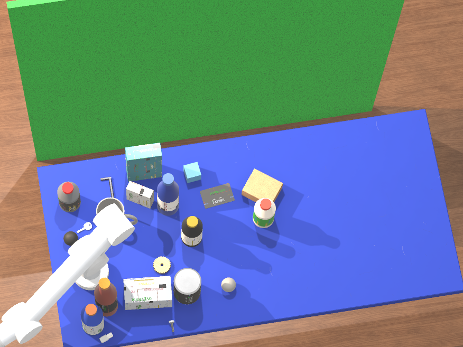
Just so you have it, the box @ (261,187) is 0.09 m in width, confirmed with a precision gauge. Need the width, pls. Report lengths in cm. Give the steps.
True size: about 9.0 cm (from the question)
There's nothing to calculate: the width is 9.0 cm.
